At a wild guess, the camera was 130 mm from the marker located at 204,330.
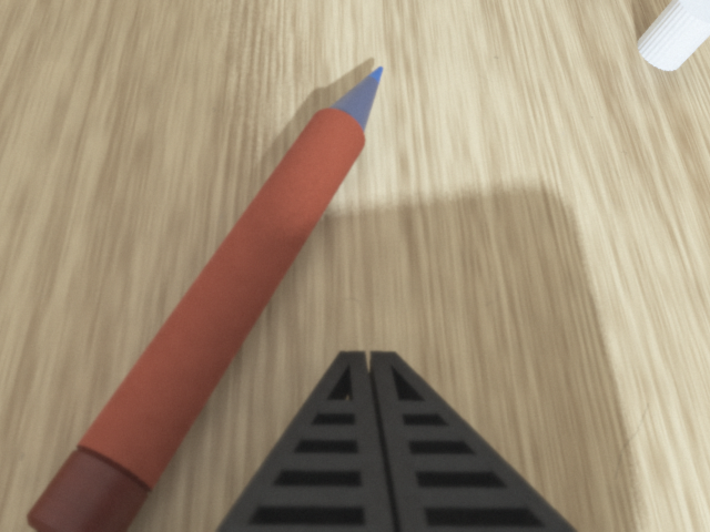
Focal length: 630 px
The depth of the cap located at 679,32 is 199 mm.
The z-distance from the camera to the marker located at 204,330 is 107 mm.
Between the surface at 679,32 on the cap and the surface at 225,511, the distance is 190 mm.
